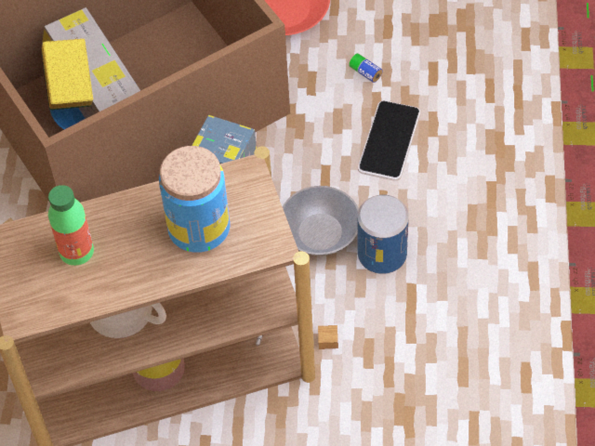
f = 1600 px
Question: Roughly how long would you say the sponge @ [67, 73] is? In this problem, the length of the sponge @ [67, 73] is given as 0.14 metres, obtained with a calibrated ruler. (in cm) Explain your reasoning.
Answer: True span = 14.0 cm (your figure)
No estimate is needed, so the answer is 14.0 cm.
